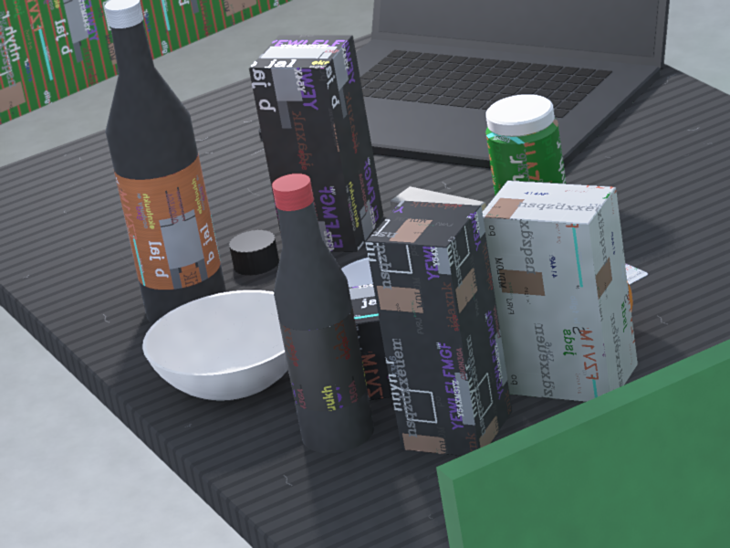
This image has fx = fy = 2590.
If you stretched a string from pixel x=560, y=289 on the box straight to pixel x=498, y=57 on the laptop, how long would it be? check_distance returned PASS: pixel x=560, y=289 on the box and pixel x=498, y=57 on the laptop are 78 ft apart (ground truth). I think there's been a mix-up: it looks like 2.3 ft, not 78 ft.
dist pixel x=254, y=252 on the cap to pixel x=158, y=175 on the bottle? About 0.5 ft apart.
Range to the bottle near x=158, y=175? The depth is 7.4 ft.
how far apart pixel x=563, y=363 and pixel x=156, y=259 They're about 1.3 ft apart.
